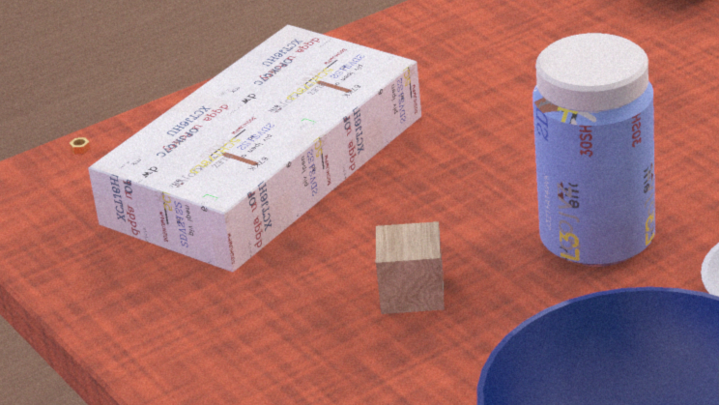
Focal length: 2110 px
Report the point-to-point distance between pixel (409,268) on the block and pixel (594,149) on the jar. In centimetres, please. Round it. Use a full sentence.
The segment joining pixel (409,268) on the block and pixel (594,149) on the jar has a length of 11 centimeters.

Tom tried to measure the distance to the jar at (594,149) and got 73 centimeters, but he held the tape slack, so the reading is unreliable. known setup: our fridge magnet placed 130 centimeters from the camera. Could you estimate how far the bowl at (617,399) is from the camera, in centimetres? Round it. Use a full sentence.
The bowl at (617,399) has a depth from the camera of 99 centimeters.

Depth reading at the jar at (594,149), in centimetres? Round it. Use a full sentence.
The z-distance from the camera to the jar at (594,149) is 104 centimeters.

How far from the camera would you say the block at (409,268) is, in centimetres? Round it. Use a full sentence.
The z-distance from the camera to the block at (409,268) is 105 centimeters.

